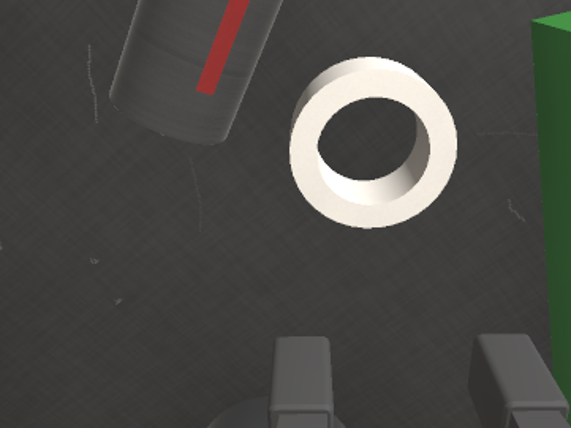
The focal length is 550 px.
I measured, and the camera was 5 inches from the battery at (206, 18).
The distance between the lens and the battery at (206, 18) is 5 inches.
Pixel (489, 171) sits 7 inches from the camera.
